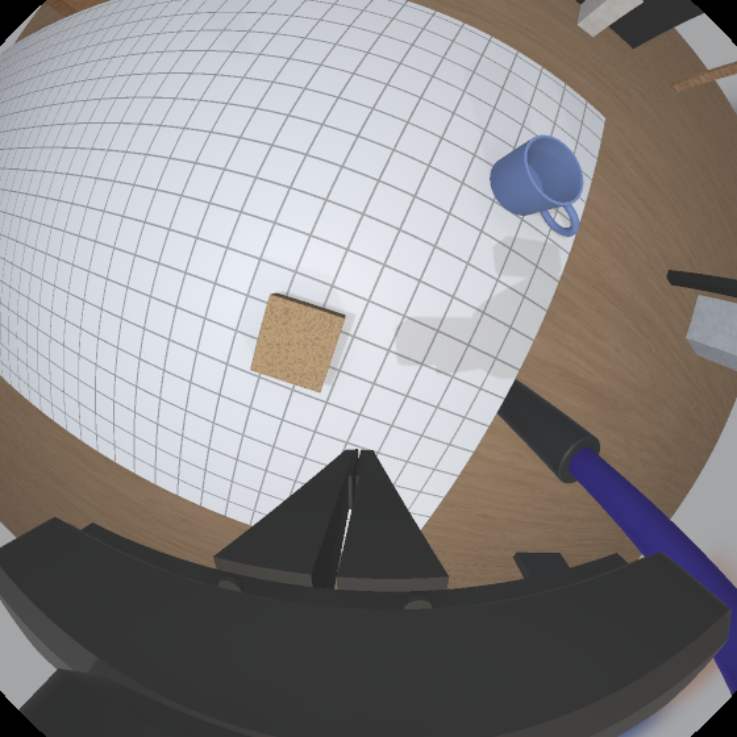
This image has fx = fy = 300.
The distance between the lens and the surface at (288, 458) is 36 cm.
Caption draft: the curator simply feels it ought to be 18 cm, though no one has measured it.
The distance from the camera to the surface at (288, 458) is 36 cm.
